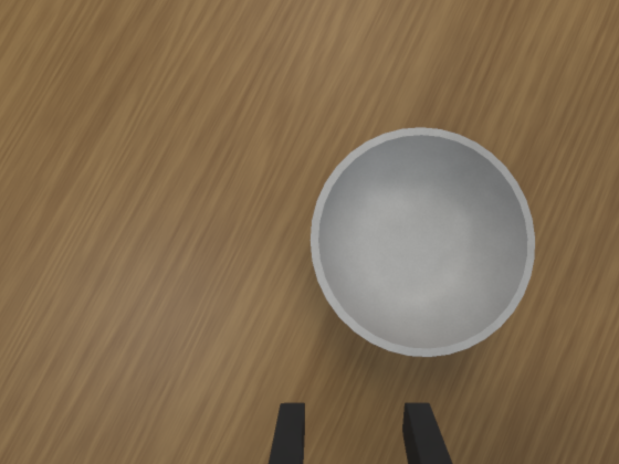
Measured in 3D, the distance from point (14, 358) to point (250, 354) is 9.2 centimeters.
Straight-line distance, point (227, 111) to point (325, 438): 14.4 centimeters.
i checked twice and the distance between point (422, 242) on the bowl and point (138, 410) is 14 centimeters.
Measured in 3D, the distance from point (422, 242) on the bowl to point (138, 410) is 14 centimeters.
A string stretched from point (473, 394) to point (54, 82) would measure 23.1 centimeters.
